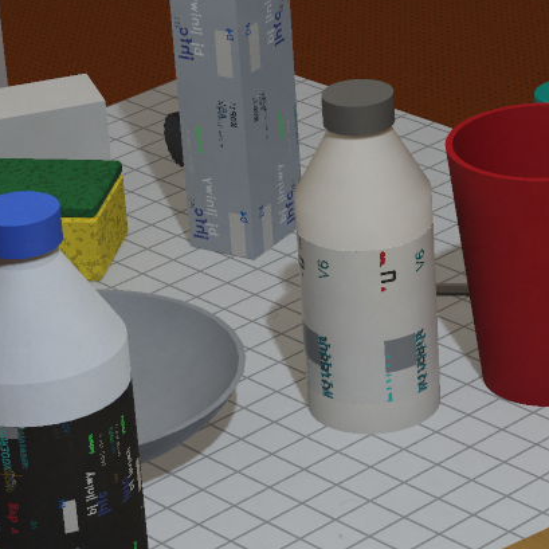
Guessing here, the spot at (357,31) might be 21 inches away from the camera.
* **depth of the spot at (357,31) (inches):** 140.9
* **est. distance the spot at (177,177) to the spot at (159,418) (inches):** 10.5
